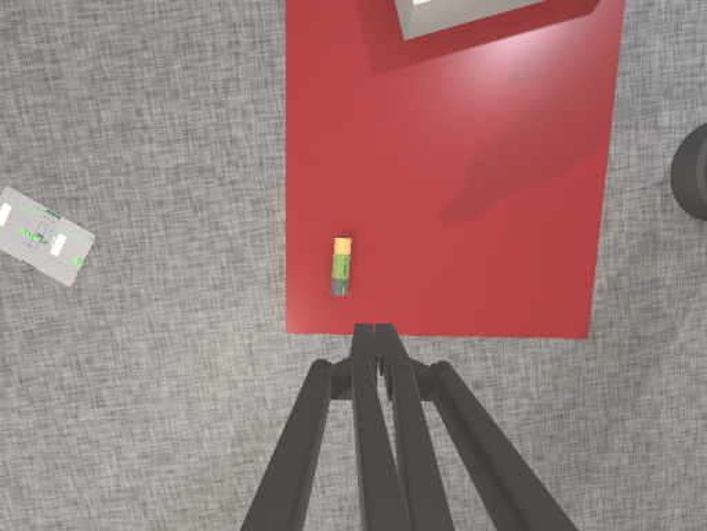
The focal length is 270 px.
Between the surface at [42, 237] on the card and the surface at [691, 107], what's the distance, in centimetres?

Approximately 58.2 centimeters.

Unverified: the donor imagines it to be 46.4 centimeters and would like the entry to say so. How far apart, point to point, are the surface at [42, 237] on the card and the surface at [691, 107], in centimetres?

That's roughly 58.2 centimeters.

